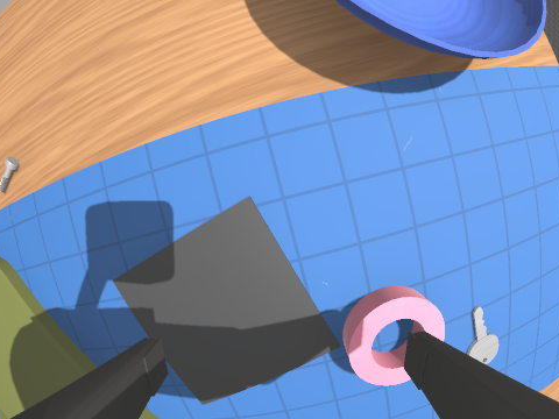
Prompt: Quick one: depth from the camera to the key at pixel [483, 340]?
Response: The camera is 15.5 centimeters from the key at pixel [483, 340].

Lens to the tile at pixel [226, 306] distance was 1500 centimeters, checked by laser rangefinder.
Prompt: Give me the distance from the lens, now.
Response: Roughly 15.8 centimeters. The 1500 centimeters figure must have the wrong number or unit.

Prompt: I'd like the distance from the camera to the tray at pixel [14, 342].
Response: The camera is 16.7 centimeters from the tray at pixel [14, 342].

